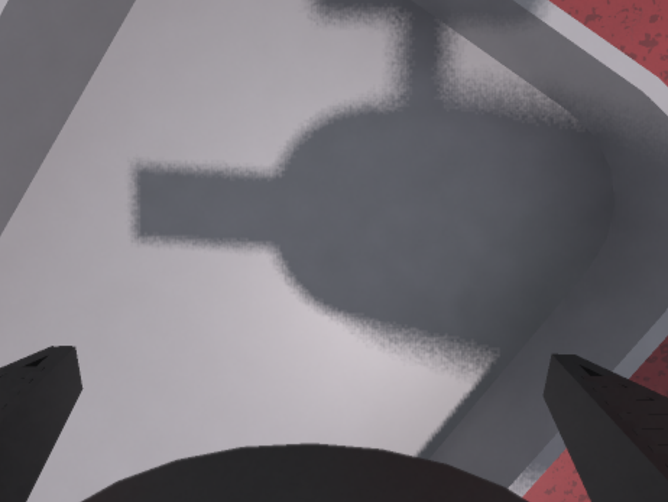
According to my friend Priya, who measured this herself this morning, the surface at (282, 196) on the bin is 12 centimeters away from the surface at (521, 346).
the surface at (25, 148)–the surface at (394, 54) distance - 16 centimeters
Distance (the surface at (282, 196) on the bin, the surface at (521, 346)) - 12 centimeters
